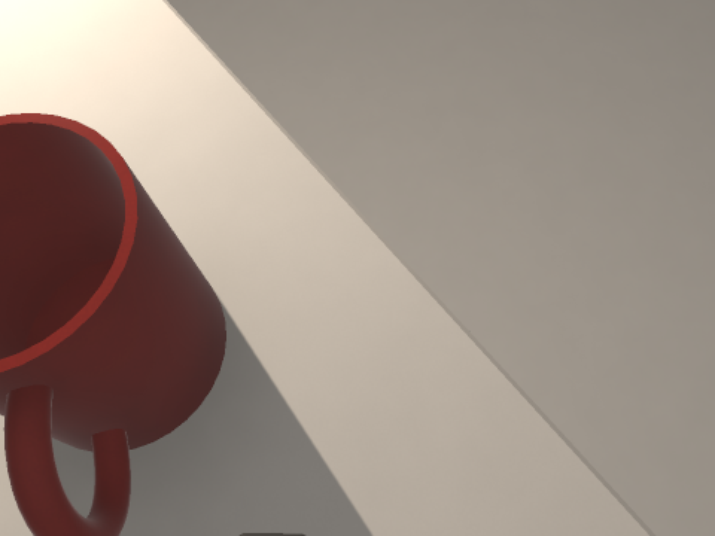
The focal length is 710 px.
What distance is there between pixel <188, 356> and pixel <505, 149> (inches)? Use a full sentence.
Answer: The 3D distance between pixel <188, 356> and pixel <505, 149> comes to 48.1 in.
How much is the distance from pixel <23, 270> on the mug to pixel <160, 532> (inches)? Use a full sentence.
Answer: A string stretched from pixel <23, 270> on the mug to pixel <160, 532> would measure 3.7 in.
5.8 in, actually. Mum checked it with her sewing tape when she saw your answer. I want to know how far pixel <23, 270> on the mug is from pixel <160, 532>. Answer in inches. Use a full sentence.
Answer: From pixel <23, 270> on the mug to pixel <160, 532> it is 5.8 in.
